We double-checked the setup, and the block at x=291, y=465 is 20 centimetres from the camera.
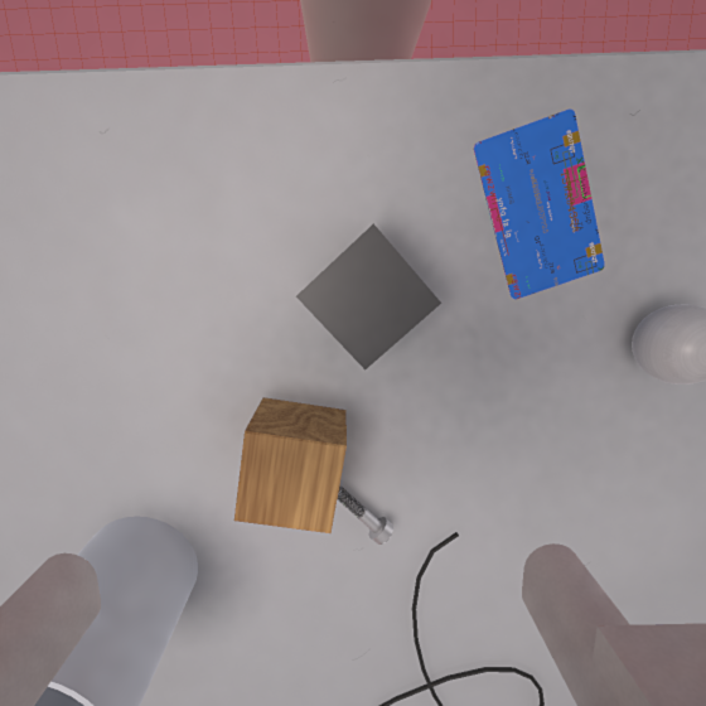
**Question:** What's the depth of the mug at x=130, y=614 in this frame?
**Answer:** 20.1 centimetres

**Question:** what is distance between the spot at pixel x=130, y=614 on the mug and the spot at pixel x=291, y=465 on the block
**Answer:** 10.5 centimetres

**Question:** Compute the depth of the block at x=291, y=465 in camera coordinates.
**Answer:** 20 centimetres

